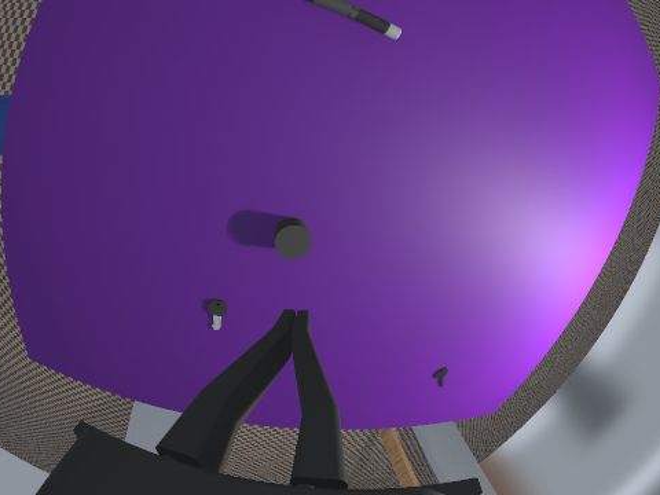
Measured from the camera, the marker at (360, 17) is 17.2 cm away.
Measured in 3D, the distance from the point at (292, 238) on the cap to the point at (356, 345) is 16.9 cm.
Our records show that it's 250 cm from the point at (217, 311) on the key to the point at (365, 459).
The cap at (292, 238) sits 22 cm from the camera.
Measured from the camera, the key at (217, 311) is 25 cm away.
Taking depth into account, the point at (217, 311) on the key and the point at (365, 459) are 250 cm apart.
